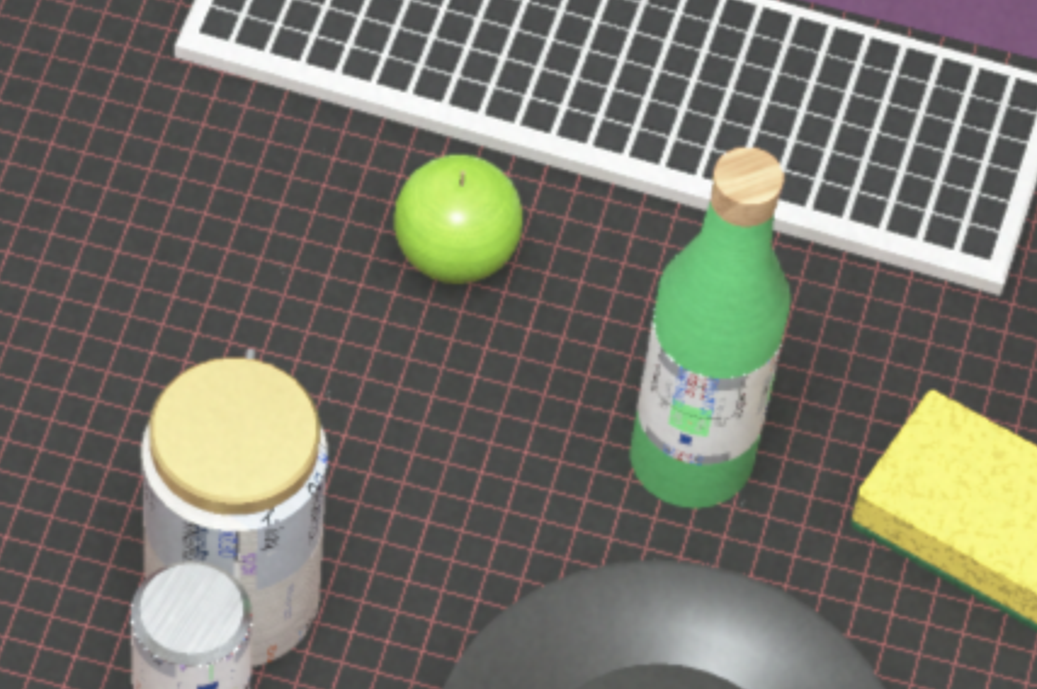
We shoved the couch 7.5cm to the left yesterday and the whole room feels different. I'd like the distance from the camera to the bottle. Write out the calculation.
Real size ≈ 5.9 cm
Edges: (653, 312), (781, 342)
Size in the image = √((781 − 653)² + (342 − 312)²) = 131 px
Focal length ≈ 4090 px
Depth = focal length × real size / size in the image = 4090 × 5.9 / 131 = 184.2 cm
